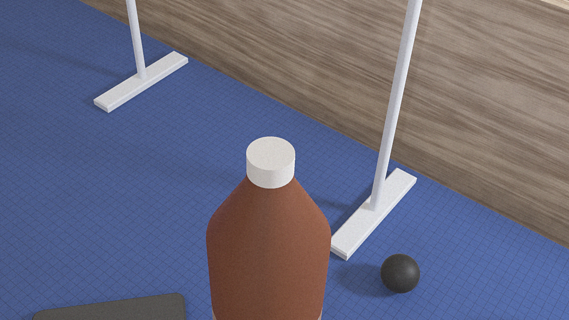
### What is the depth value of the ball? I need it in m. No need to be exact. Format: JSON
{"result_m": 0.65}

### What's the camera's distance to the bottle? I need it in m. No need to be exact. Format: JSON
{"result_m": 0.4}

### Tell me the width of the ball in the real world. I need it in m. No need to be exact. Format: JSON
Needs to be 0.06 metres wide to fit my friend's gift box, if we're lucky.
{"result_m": 0.04}

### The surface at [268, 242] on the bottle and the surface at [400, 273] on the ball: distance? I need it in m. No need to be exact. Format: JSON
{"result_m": 0.3}

